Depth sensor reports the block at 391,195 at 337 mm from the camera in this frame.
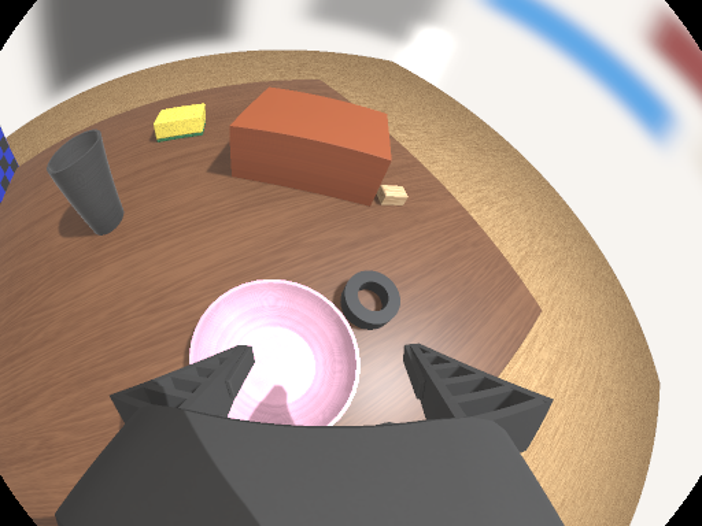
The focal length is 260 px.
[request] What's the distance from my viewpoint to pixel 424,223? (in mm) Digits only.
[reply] 355
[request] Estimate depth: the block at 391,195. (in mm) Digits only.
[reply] 337
